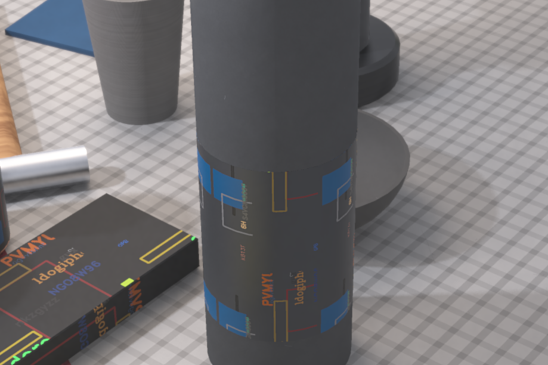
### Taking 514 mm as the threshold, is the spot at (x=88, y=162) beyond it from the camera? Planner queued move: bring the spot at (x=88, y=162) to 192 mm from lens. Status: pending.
Yes

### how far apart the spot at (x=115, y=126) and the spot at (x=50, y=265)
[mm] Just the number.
208

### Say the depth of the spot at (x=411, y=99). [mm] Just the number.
1080

